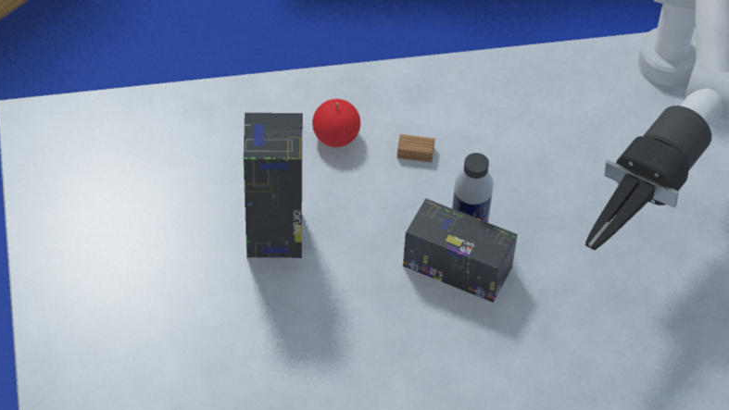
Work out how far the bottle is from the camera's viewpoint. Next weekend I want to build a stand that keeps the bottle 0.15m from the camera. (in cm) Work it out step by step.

Actual size ≈ 4.5 cm
Opposite edges: (455, 183), (492, 188)
Size in pixels = √((492 − 455)² + (188 − 183)²) = 37 px
Focal length ≈ 2010 px
Distance = focal length × actual size / size in pixels = 2010 × 4.5 / 37 = 244.5 cm
